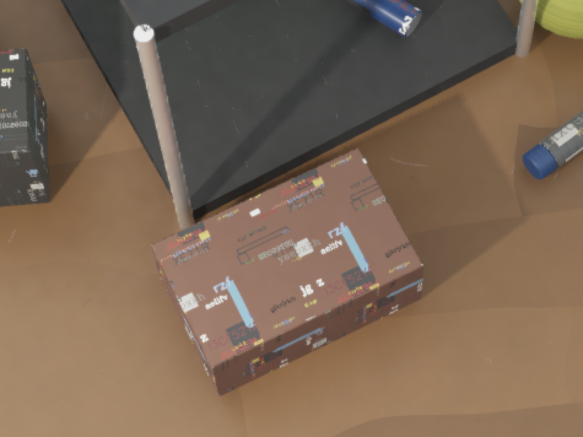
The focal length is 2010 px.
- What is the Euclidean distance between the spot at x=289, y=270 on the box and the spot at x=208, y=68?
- ~155 mm
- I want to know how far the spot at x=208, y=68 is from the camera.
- ~1170 mm
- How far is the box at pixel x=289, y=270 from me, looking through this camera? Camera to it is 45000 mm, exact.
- Roughly 1079 mm. The 45000 mm figure must have the wrong number or unit.
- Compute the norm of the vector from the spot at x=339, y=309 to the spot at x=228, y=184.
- ~113 mm
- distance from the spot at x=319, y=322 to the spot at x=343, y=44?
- ~183 mm
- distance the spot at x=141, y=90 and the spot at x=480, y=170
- ~202 mm
